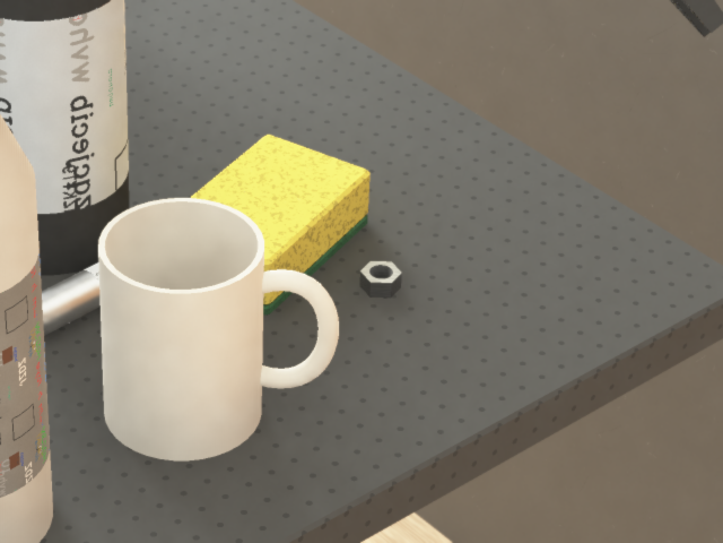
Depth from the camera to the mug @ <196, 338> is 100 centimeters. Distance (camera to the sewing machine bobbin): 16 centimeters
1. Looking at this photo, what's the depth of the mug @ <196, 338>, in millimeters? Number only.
1000
